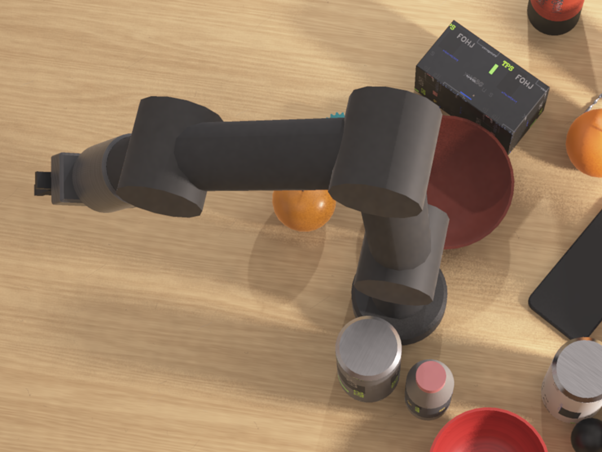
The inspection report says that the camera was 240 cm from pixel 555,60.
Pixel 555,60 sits 240 cm from the camera.
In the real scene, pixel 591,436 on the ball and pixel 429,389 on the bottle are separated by 23 cm, point to point.
